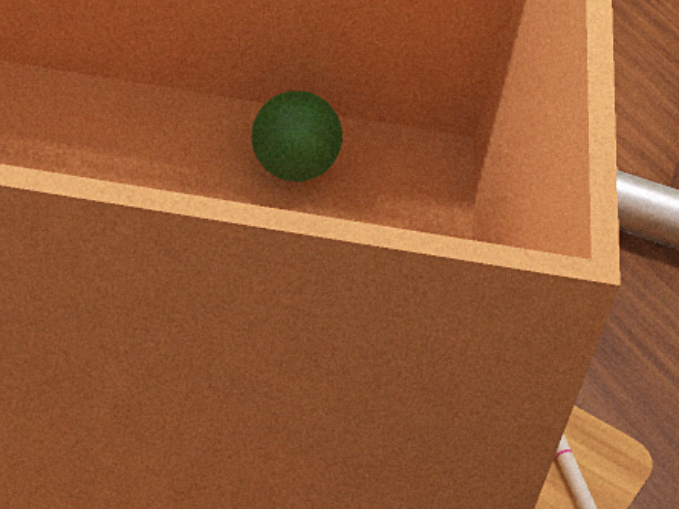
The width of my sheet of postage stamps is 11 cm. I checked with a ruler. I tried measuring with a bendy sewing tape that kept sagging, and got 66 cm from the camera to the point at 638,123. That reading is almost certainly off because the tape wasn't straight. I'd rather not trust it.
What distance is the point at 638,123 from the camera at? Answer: 128.1 cm
